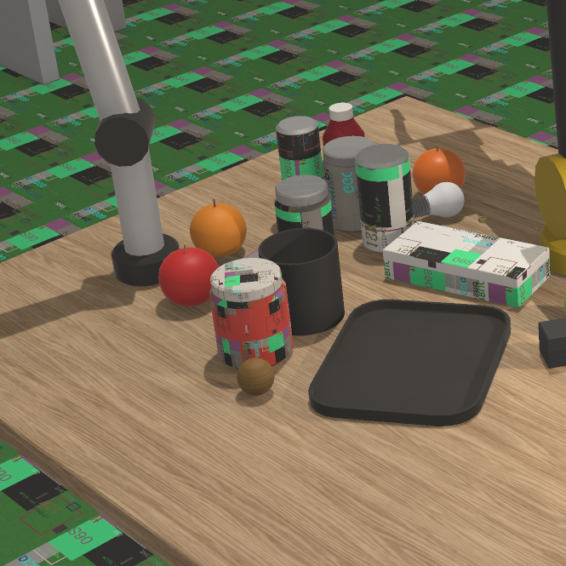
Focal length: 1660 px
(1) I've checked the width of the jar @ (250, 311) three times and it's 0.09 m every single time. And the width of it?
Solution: 0.09 m
